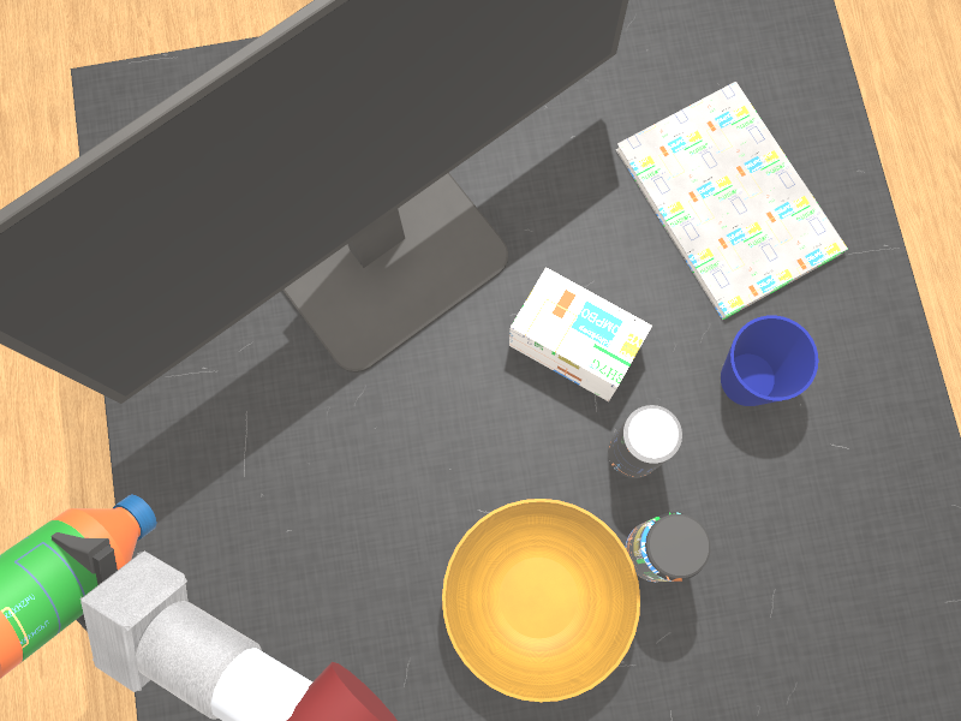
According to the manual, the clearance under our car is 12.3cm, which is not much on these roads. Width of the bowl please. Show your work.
Depth ≈ 96.2 cm
Opposite edges: (442, 600), (639, 600)
Apparent size = 639 − 442 = 197 px
Focal length ≈ 1010 px
Physical size = depth × apparent size / focal length = 96.2 × 197 / 1010 = 18.8 cm
